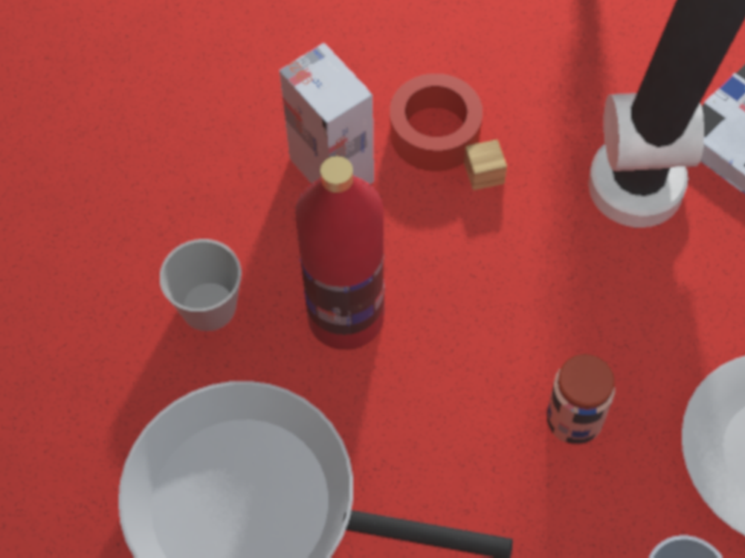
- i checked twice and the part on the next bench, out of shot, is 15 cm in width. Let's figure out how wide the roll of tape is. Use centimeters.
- 11 cm
